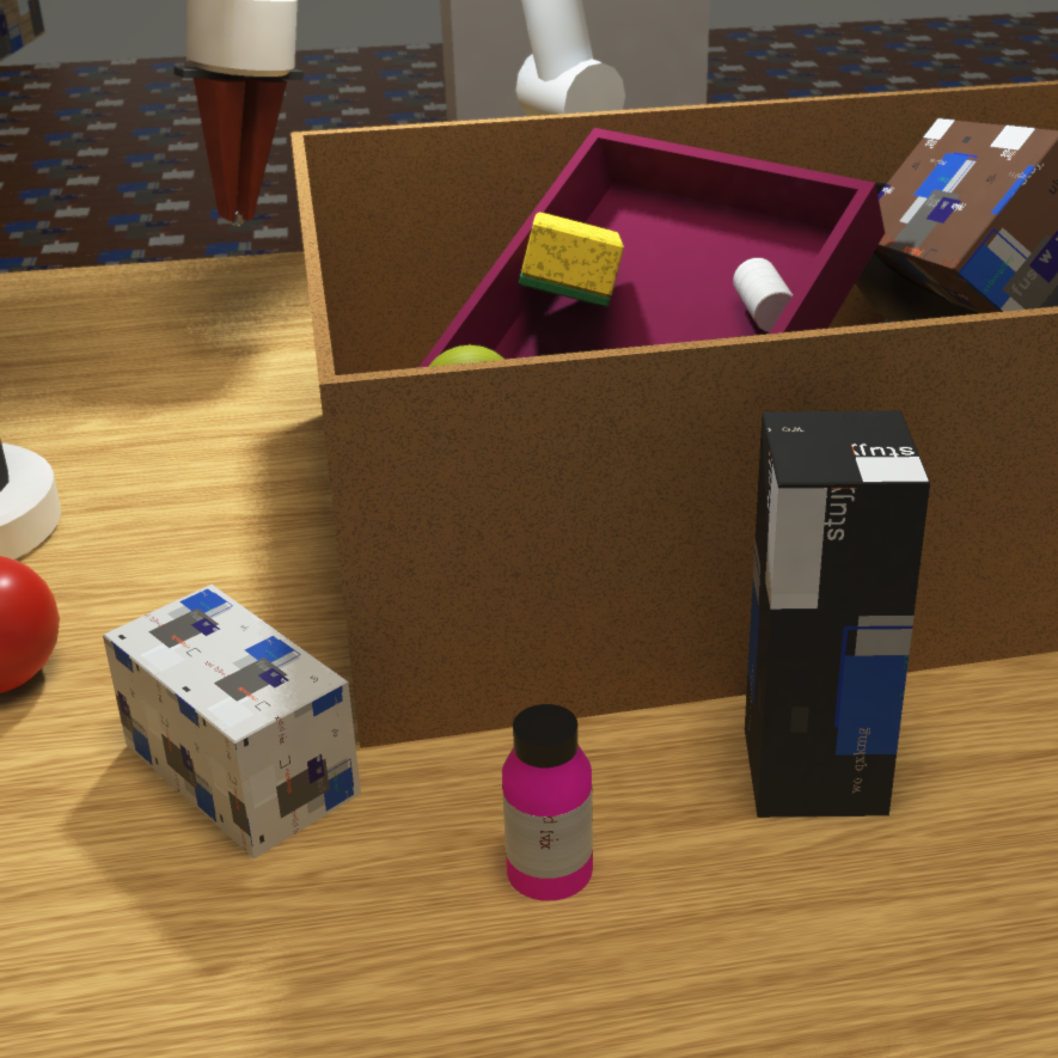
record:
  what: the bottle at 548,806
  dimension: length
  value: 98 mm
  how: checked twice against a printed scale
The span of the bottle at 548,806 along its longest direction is 98 mm.
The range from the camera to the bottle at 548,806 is 688 mm.
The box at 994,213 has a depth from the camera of 855 mm.
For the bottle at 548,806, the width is 41 mm.
